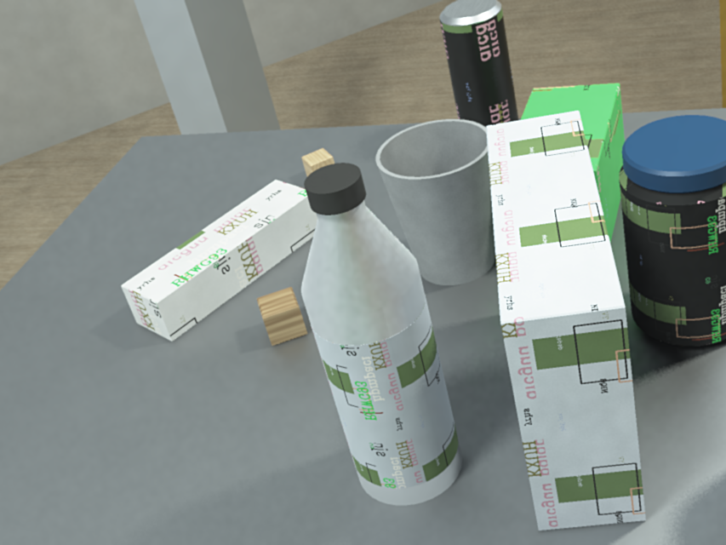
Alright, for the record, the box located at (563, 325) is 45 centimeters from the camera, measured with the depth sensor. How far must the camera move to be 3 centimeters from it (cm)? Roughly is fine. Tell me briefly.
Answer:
That would be 42 centimeters.
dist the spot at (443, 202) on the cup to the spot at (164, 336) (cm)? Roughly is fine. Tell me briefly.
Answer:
Straight-line distance, the spot at (443, 202) on the cup to the spot at (164, 336): 22 centimeters.
